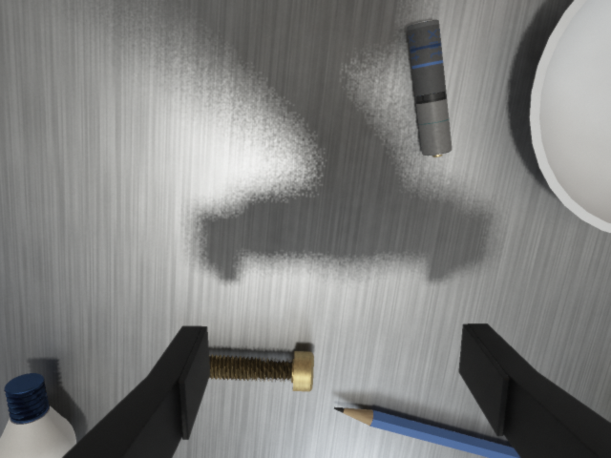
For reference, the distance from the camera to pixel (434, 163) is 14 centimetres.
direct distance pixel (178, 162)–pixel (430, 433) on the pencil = 11.8 centimetres
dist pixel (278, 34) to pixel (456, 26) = 4.8 centimetres
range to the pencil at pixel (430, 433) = 15.9 centimetres
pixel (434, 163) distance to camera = 14 centimetres
